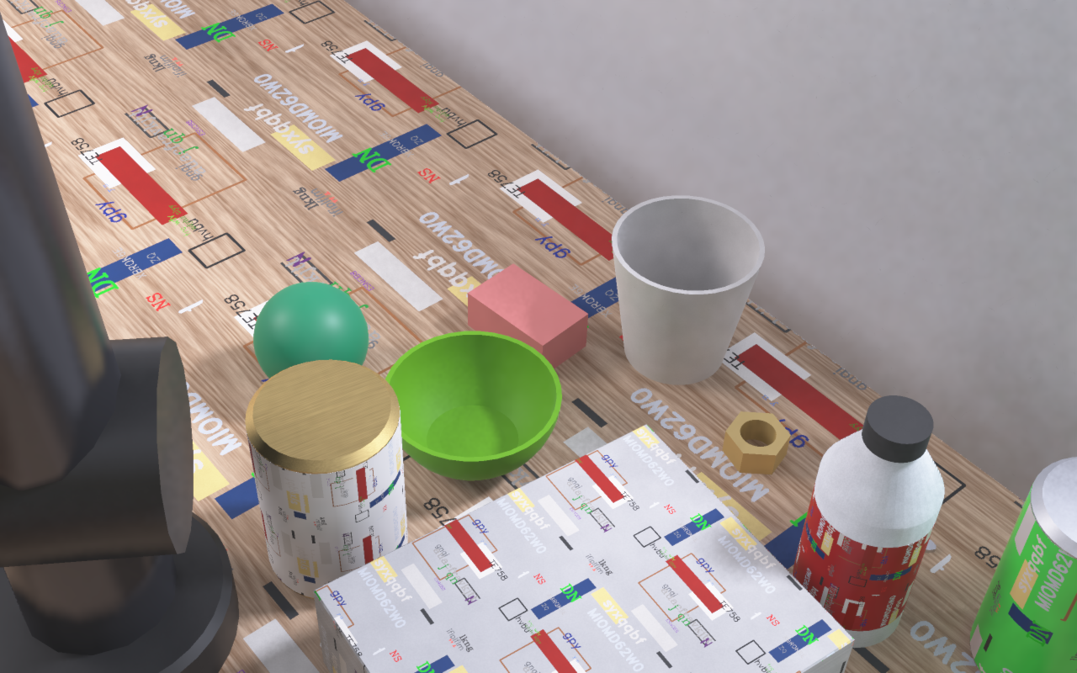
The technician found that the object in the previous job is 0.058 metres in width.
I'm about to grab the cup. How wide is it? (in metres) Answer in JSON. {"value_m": 0.08}
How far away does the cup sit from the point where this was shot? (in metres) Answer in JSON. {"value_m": 0.853}
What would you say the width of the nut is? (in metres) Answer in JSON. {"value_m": 0.036}
